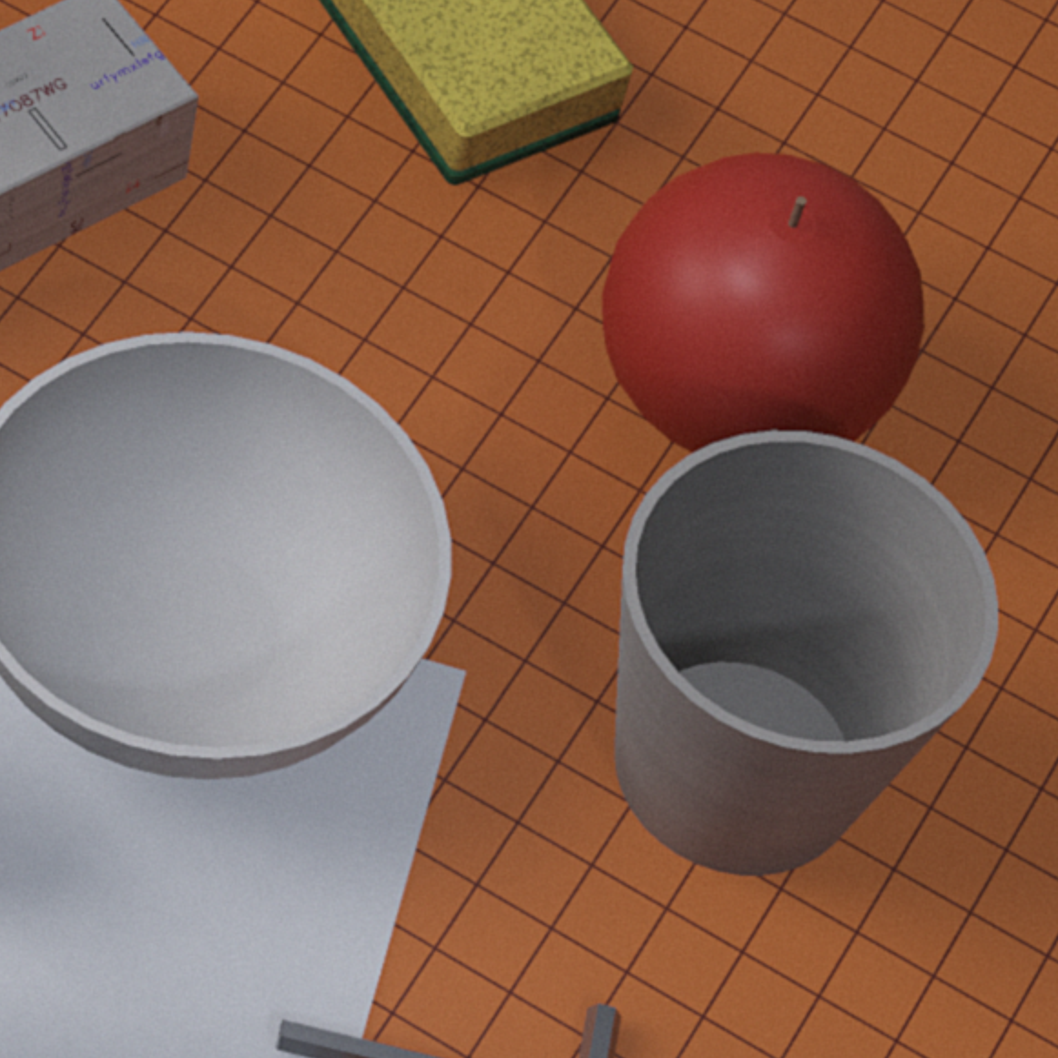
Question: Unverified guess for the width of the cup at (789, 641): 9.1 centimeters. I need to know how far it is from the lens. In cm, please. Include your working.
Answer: True size ≈ 11.0 cm
Edges: (624, 794), (917, 475)
Size in pixels = sqrt((917 - 624)^2 + (794 - 475)^2) = 433 px
Focal length ≈ 4140 px
Distance = focal length * true size / size in pixels = 4140 * 11.0 / 433 = 105.2 cm
